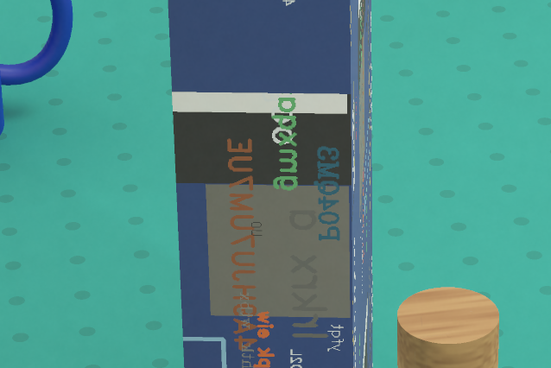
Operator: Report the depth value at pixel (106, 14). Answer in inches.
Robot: approximately 60.7 in
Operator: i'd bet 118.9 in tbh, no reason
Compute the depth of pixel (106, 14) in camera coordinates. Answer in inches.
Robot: approximately 60.7 in
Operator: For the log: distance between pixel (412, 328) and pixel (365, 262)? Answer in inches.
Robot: approximately 10 in
